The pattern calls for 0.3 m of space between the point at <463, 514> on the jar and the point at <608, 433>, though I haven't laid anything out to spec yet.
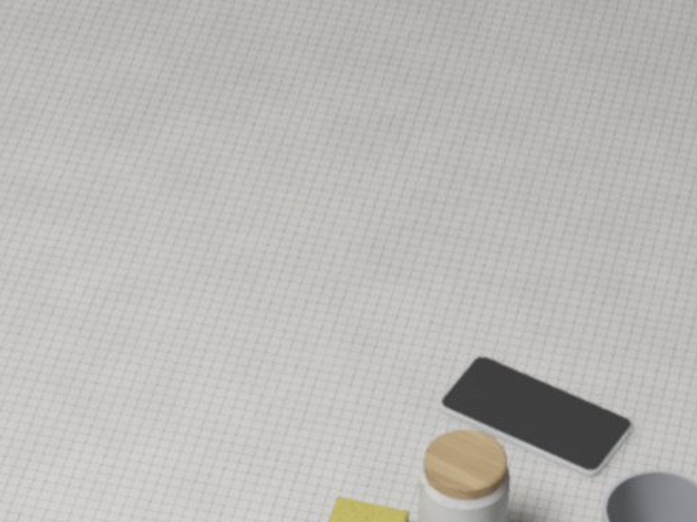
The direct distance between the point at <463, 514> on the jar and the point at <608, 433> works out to 0.24 m.
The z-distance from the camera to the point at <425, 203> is 3.5 m.
